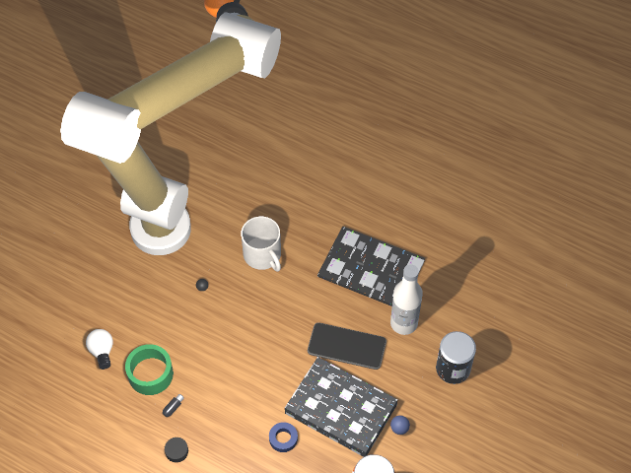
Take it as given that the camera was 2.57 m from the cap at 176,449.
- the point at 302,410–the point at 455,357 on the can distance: 0.34 m
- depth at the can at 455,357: 2.58 m
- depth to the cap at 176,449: 2.57 m
